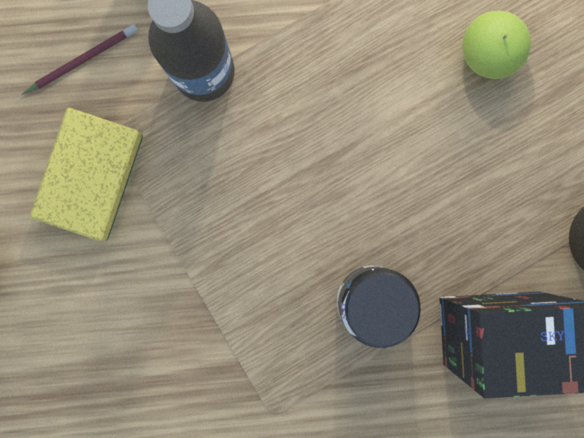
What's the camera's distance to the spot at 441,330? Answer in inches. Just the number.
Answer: 32.5
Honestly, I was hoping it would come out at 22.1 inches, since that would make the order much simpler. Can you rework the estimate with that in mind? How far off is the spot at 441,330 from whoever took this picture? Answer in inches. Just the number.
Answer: 32.5
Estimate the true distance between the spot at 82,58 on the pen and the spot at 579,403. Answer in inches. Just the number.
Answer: 22.6
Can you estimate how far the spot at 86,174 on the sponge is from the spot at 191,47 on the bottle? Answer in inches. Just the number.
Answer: 7.9
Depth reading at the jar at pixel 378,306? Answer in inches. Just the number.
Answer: 28.5
